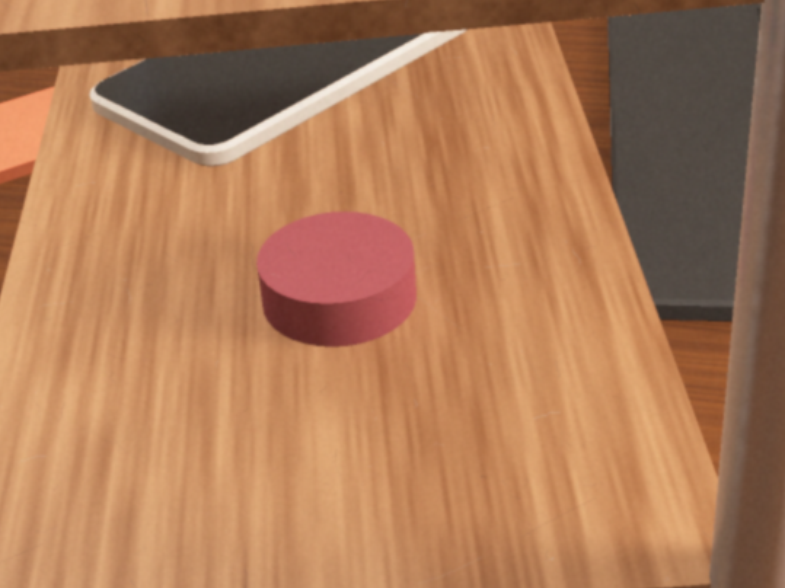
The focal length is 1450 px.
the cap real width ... 1.7 in
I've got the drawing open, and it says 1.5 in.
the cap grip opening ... 1.5 in
